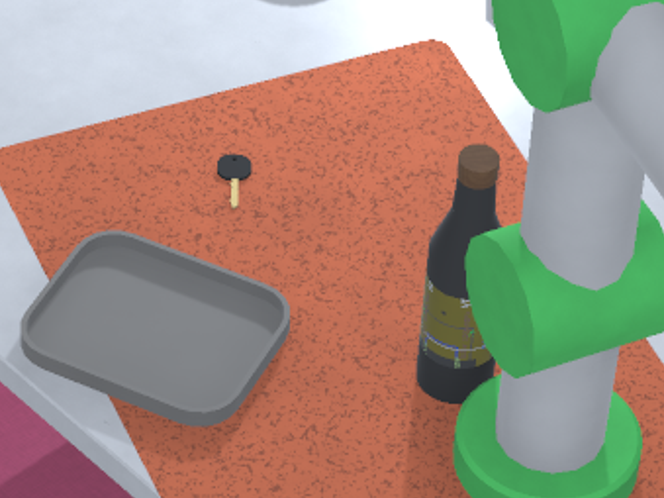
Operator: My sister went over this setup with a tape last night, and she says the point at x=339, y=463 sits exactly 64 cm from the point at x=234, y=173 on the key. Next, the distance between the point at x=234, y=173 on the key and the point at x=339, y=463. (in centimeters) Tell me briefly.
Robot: Using the given value, 64 cm.
